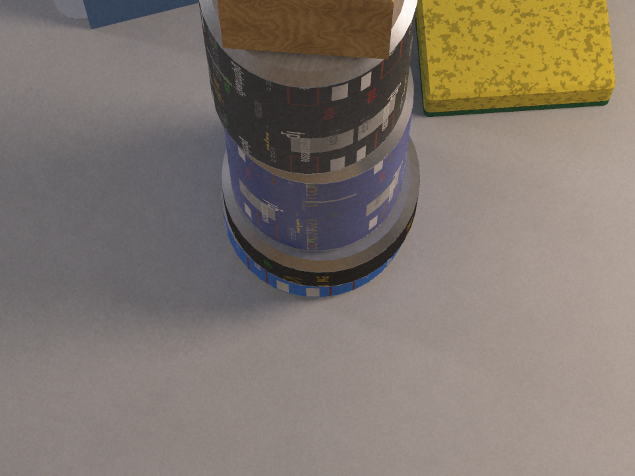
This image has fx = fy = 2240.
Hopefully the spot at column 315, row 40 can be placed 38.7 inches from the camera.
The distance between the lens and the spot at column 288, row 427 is 39.4 inches.
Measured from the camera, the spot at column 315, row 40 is 28.5 inches away.
